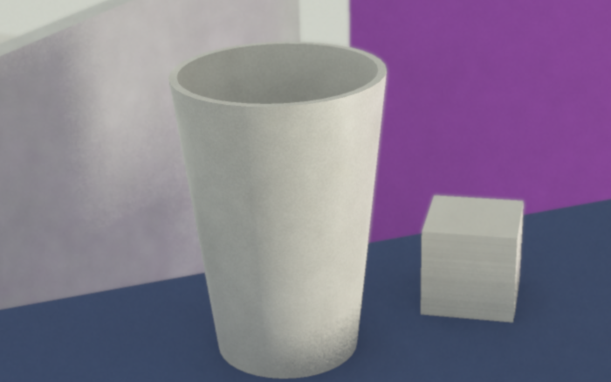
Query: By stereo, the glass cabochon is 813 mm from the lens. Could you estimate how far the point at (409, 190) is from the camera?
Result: 1173 mm.
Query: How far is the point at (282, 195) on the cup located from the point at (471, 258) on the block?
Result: 103 mm.
